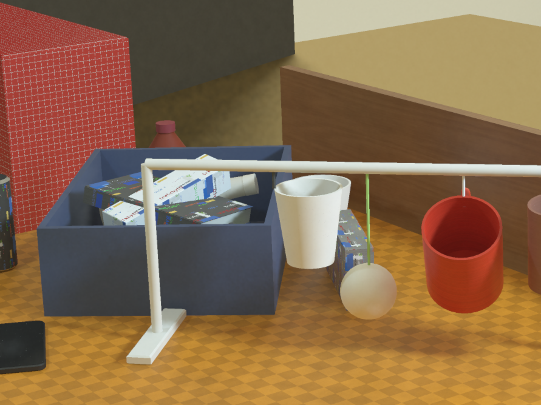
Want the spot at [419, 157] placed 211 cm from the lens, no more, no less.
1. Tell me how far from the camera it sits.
222 cm.
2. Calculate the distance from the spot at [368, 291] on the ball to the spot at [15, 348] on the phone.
44 cm.
